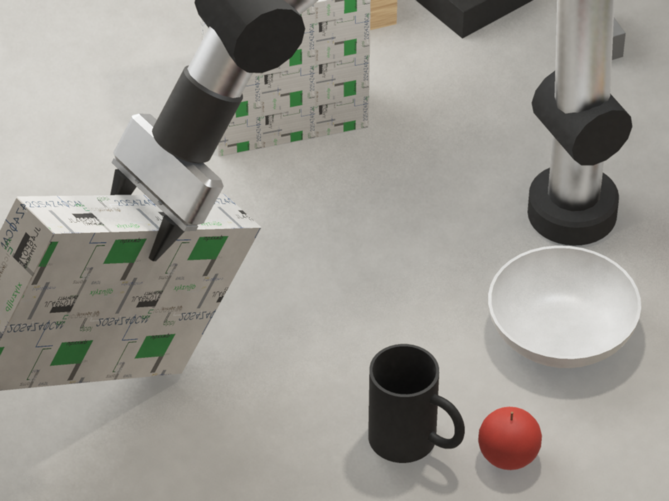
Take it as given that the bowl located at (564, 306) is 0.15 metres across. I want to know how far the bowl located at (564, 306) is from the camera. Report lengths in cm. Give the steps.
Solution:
Actual span = 15.0 cm (your figure)
Edges: (489, 306), (640, 306)
Span in the image = 640 − 489 = 151 px
Focal length ≈ 2650 px
Distance from the camera = focal length × actual span / span in the image = 2650 × 15.0 / 151 = 263.2 cm
